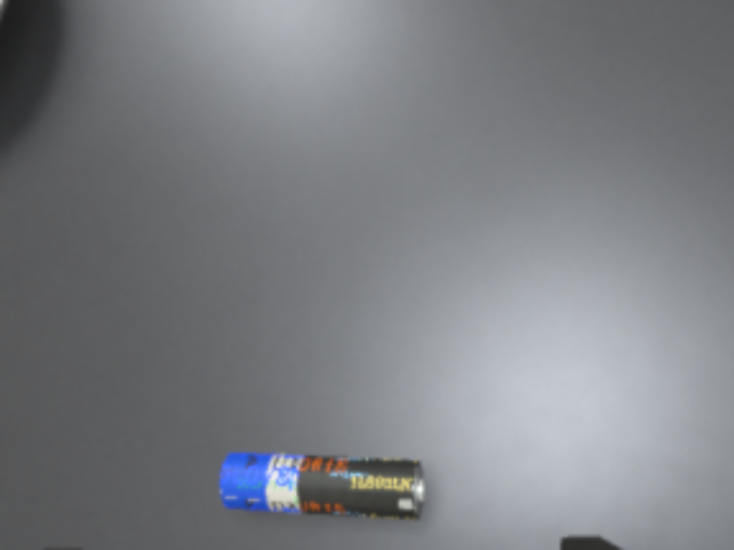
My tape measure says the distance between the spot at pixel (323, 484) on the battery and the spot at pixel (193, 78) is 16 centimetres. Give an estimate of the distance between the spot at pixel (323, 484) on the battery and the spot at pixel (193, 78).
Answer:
16 centimetres.
